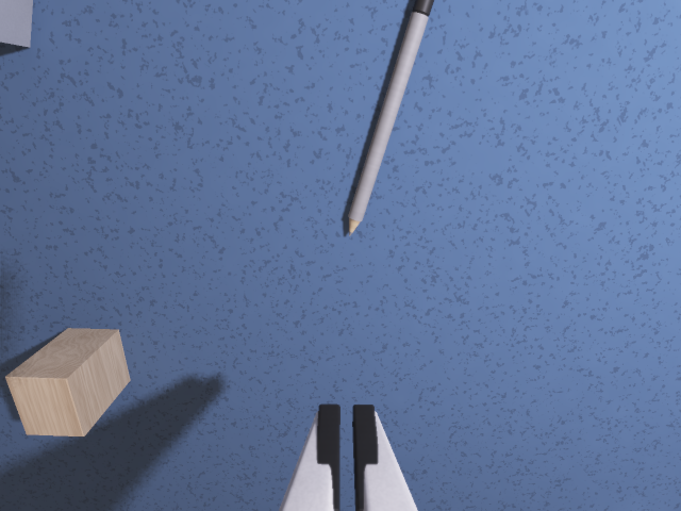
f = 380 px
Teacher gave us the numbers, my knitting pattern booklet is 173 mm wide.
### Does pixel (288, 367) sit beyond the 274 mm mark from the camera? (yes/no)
no

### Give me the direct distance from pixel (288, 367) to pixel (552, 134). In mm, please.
191 mm

